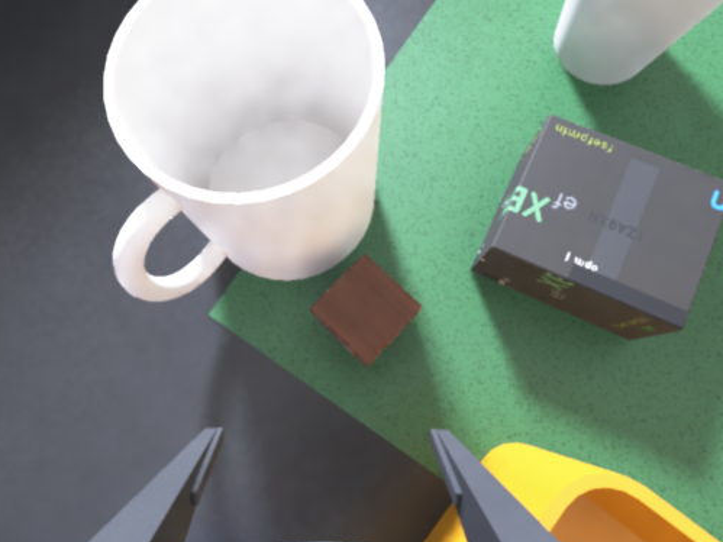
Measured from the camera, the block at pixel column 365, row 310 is 0.21 meters away.
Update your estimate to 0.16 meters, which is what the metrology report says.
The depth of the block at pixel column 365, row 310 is 0.16 meters.
